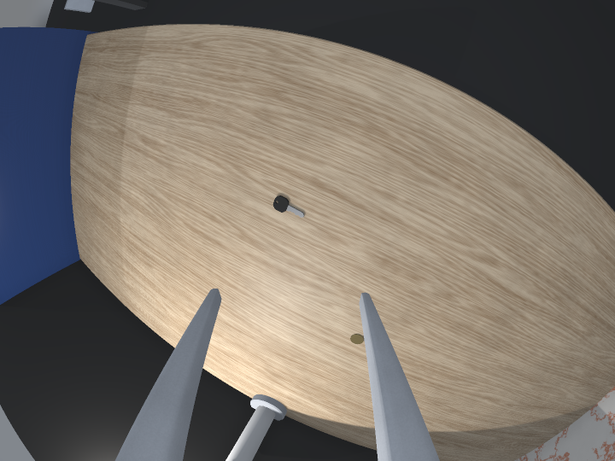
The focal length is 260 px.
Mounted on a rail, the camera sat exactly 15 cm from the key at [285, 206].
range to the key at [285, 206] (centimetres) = 15
